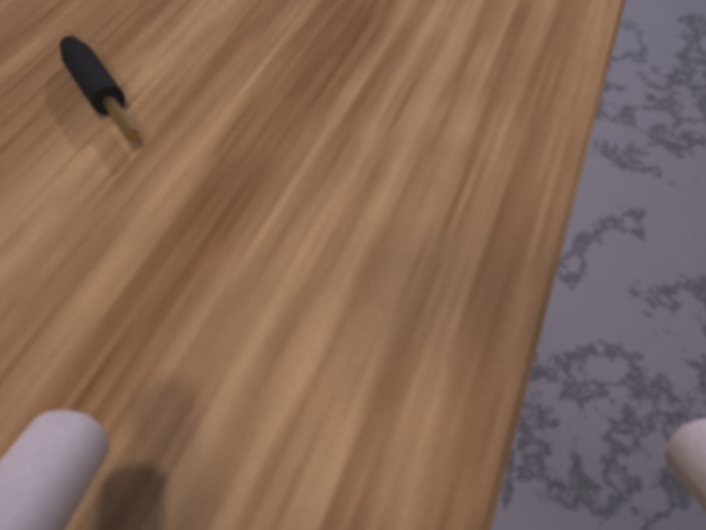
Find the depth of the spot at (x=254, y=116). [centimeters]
About 16.9 centimetres.
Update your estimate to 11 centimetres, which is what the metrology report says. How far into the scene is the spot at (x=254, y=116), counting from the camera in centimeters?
11 centimetres.
